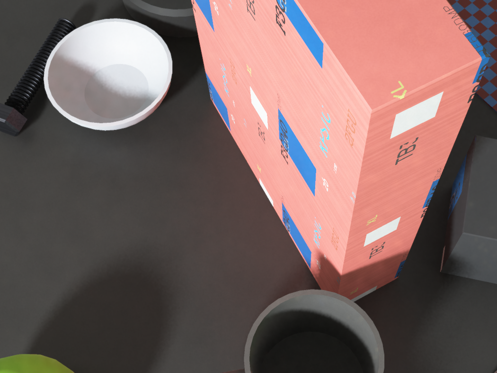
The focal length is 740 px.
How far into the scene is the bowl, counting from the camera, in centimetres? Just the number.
59.1

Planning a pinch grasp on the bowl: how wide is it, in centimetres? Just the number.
9.6

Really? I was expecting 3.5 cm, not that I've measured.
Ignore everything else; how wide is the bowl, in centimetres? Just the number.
9.6

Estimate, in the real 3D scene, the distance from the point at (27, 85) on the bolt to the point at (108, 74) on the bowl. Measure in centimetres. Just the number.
6.2

